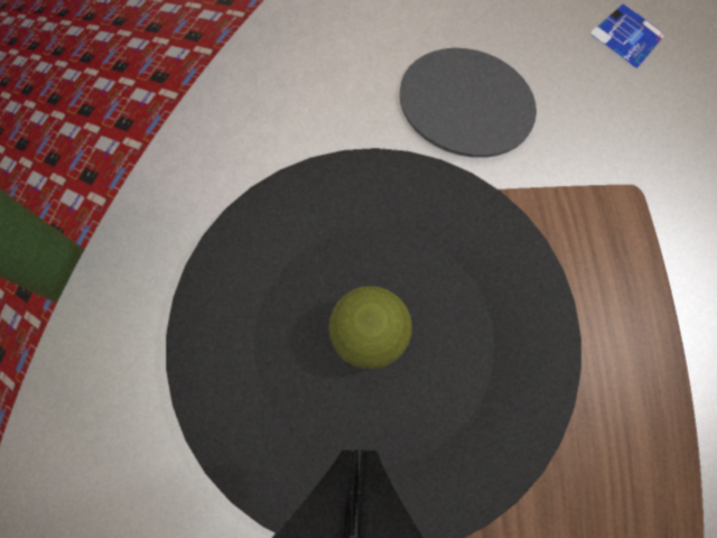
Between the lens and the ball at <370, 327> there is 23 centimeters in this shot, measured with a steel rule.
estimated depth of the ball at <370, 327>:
23 centimeters
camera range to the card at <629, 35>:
36.6 centimeters
